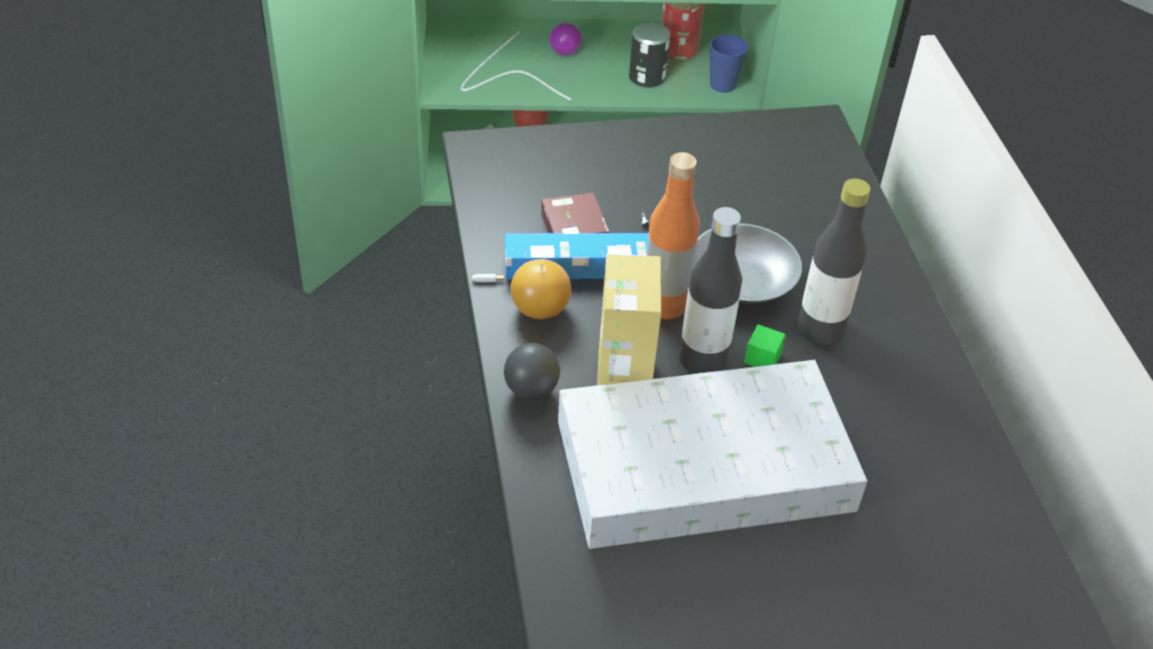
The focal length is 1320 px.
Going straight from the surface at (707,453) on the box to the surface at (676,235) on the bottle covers 0.3 m.
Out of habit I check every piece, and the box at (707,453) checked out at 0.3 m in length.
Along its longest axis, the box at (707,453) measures 0.3 m.
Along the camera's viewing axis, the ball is 1.5 m out.
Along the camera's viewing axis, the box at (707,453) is 1.4 m out.
